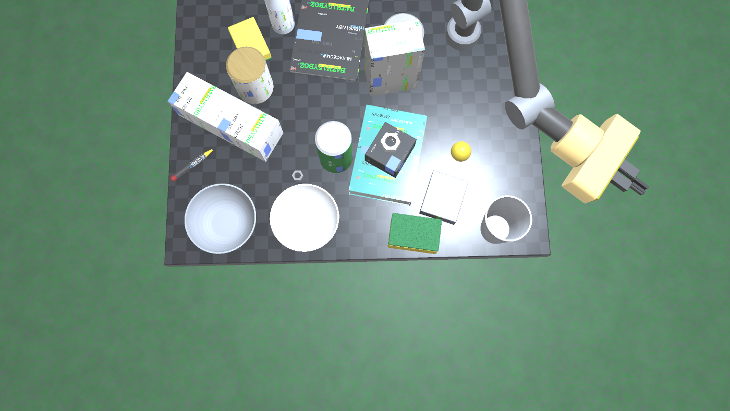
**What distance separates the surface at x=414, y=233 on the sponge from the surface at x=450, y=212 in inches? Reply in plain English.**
Just about 3.3 inches.

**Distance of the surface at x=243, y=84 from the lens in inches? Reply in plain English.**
Looks like 43.6 inches.

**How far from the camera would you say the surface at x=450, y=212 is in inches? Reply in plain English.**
Roughly 44.5 inches.

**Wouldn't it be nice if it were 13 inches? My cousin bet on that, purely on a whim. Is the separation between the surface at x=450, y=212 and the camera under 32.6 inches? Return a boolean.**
False

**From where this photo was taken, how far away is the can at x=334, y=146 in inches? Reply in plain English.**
It's roughly 41.7 inches from the lens.

